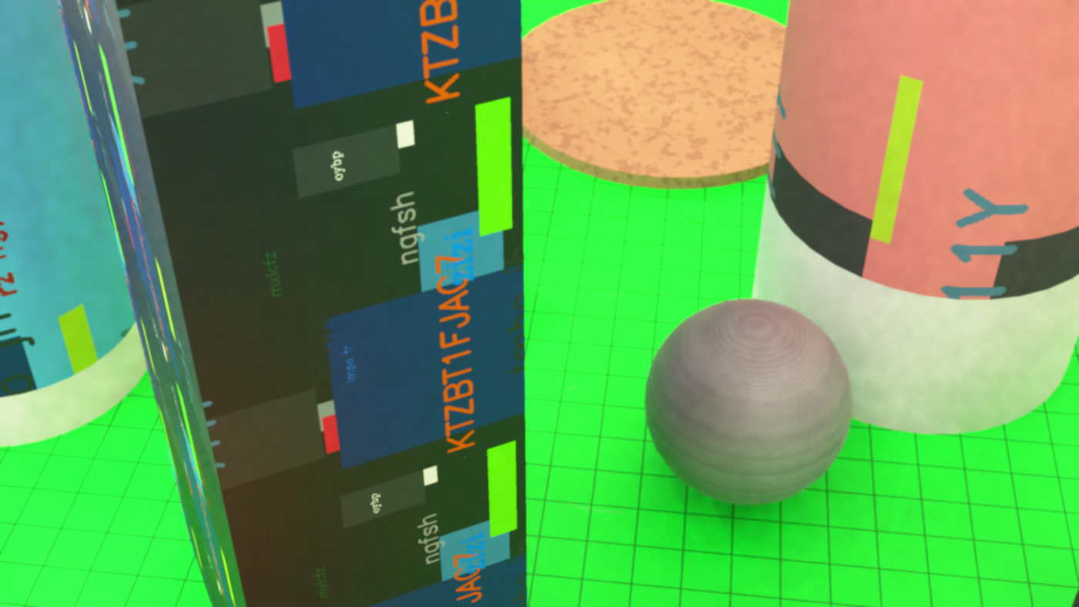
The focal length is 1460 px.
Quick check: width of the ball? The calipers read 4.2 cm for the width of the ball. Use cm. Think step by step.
Actual size ≈ 4.2 cm, as given
No estimate is needed, so the answer is 4.2 cm.
